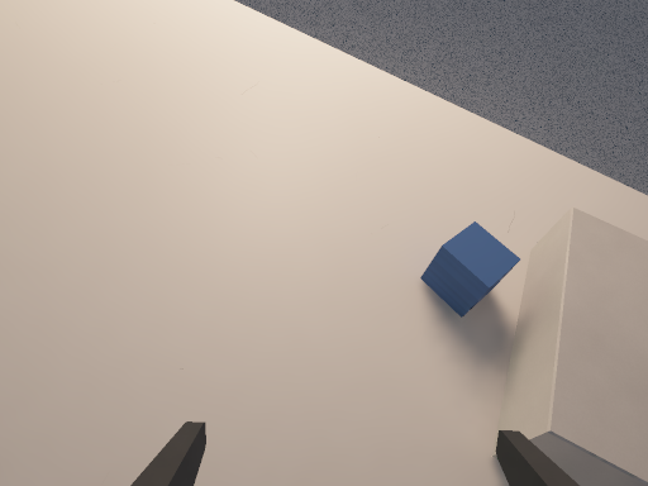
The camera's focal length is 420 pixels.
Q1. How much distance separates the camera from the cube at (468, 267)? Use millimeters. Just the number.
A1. 217

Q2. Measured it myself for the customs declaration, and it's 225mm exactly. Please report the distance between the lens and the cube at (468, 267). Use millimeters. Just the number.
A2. 225

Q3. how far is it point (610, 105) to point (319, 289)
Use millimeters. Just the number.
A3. 2464

